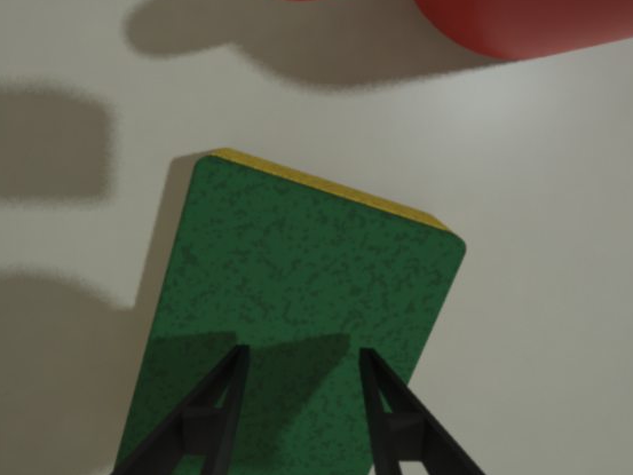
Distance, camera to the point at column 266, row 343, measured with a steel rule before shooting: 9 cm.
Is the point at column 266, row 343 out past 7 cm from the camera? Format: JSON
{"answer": true}
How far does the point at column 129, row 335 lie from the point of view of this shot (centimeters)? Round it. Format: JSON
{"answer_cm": 11}
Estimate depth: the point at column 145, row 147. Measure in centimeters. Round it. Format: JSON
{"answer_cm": 10}
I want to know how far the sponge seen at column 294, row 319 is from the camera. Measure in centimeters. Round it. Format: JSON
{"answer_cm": 9}
